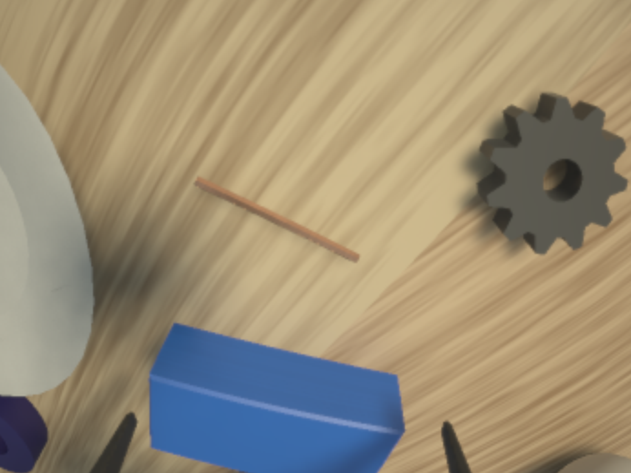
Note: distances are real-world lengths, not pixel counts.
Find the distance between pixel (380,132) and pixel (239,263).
0.058 meters

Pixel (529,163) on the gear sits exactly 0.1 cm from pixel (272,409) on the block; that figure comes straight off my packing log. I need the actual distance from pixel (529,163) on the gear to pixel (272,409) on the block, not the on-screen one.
0.1 cm can't be right. It looks like about 0.101 meters.

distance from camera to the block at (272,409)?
0.121 meters

